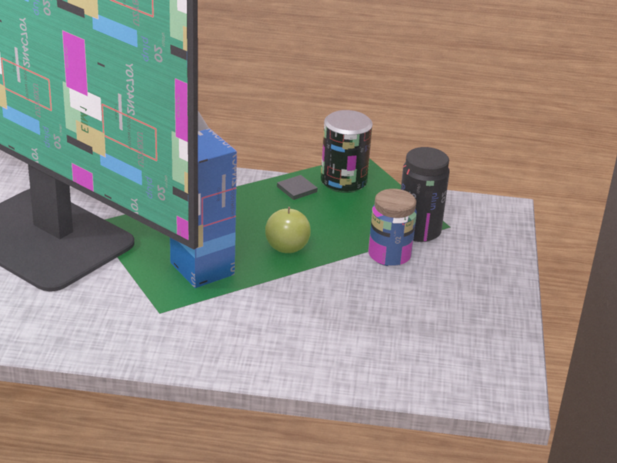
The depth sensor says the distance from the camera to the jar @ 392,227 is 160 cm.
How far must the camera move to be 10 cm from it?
150 cm

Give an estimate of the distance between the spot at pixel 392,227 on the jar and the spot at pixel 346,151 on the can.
20 cm

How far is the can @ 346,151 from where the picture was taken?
176 cm

